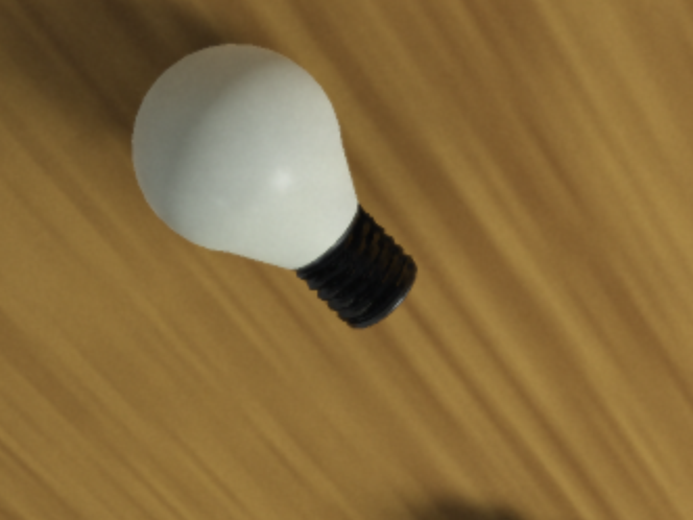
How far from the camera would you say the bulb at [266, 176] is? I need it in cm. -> 14.9 centimetres, roughly.
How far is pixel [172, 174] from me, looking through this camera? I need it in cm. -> 15 centimetres, roughly.
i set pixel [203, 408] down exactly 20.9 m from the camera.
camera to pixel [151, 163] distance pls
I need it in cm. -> It's roughly 15.2 centimetres from the lens.
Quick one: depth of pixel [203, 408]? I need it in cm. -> Roughly 20.9 centimetres. The 20.9 m figure must have the wrong number or unit.
